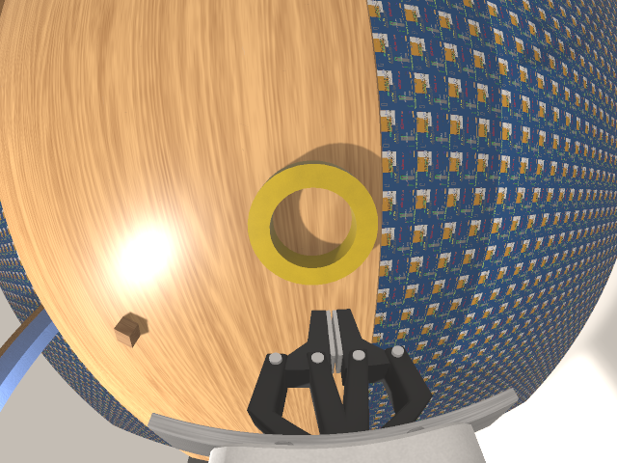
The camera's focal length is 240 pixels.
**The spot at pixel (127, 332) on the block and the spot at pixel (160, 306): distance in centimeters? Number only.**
8.5

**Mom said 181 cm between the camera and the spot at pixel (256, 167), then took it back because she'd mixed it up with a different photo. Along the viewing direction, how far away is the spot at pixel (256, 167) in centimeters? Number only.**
21

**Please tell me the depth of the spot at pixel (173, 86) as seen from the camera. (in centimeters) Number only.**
17.5

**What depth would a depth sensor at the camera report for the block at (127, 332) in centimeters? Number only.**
27

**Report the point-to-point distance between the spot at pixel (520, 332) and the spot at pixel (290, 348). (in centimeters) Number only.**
246.3

